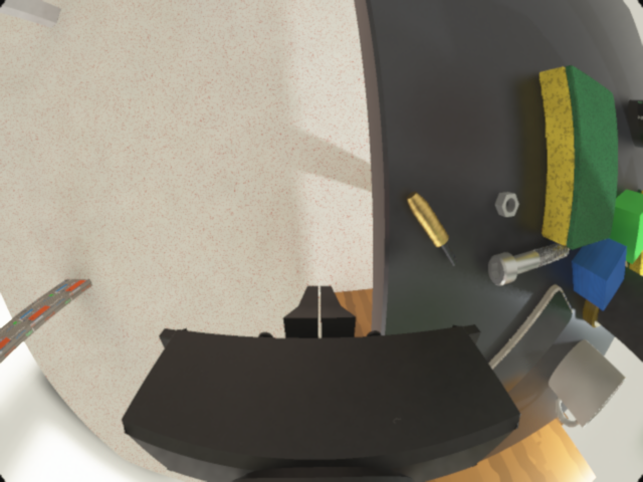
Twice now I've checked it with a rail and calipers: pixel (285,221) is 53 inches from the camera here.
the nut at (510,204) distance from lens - 5.9 inches.
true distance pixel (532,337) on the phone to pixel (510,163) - 7.8 inches.
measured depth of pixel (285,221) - 53 inches.
